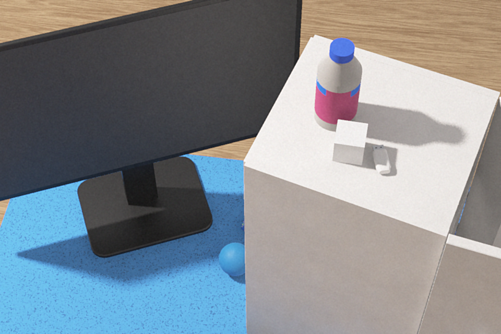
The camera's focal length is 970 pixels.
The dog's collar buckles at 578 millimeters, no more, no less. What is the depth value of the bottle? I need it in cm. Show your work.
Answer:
Real size ~ 5.4 cm
Endpoints: (316, 82), (360, 86)
Size in the image = sqrt((360 - 316)**2 + (86 - 82)**2) = 44 px
Distance = focal length * real size / size in the image = 970 * 5.4 / 44 = 119.0 cm
